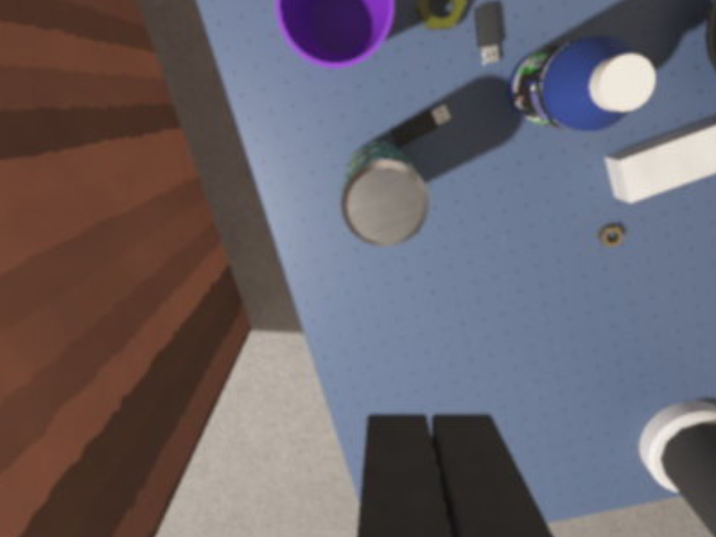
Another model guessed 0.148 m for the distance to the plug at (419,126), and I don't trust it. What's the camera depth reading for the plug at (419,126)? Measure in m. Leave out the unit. 0.415
